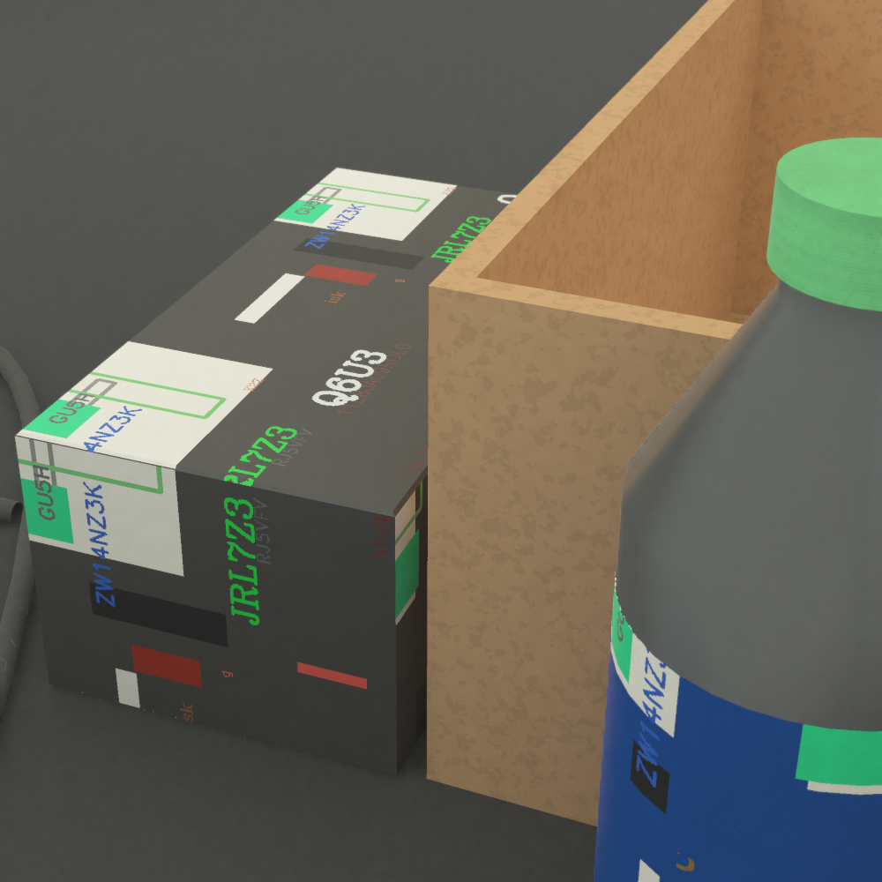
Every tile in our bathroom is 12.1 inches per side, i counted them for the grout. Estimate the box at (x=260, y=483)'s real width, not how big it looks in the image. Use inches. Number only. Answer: 3.5
